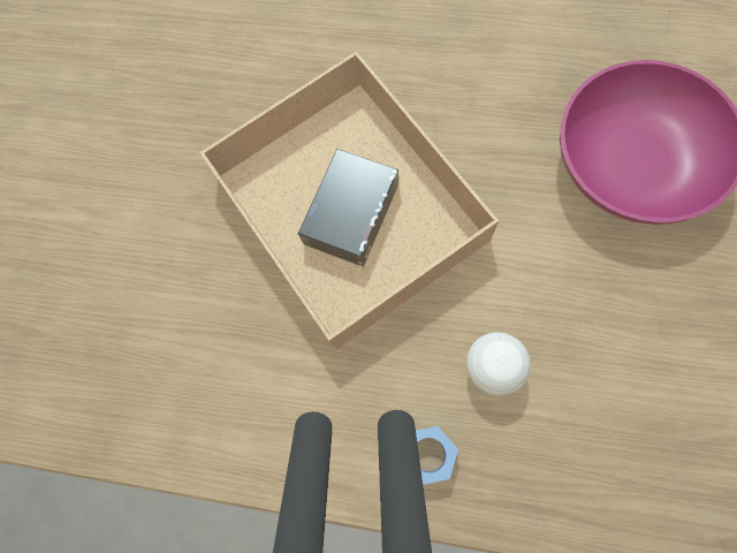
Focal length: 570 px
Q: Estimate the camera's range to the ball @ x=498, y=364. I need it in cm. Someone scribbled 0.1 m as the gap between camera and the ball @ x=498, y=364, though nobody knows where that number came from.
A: around 34.2 centimetres
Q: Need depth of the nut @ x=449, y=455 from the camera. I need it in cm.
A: around 35.1 centimetres
